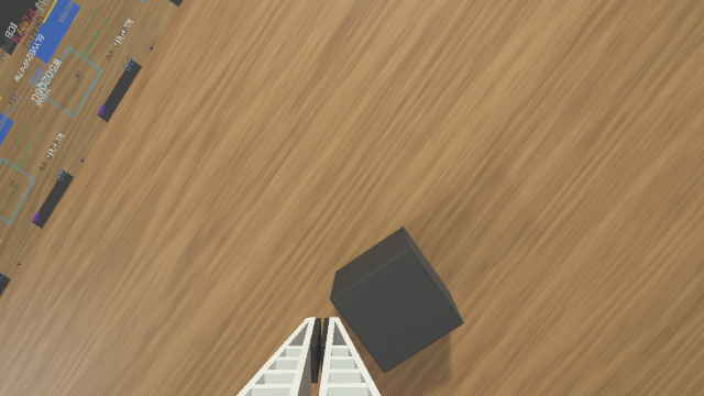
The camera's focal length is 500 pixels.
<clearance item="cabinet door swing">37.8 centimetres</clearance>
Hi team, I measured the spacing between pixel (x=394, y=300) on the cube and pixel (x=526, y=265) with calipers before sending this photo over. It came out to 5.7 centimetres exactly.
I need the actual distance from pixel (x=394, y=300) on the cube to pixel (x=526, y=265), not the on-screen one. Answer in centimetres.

Measured point to point, pixel (x=394, y=300) on the cube and pixel (x=526, y=265) are 5.7 centimetres apart.

